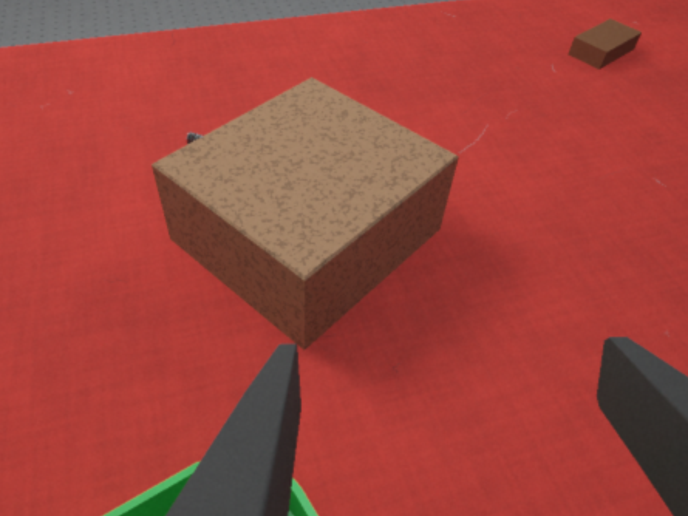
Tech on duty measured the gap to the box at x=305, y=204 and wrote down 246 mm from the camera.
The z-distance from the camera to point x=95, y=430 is 228 mm.
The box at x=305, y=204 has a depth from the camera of 246 mm.
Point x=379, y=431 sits 235 mm from the camera.
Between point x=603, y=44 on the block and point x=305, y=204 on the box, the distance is 321 mm.
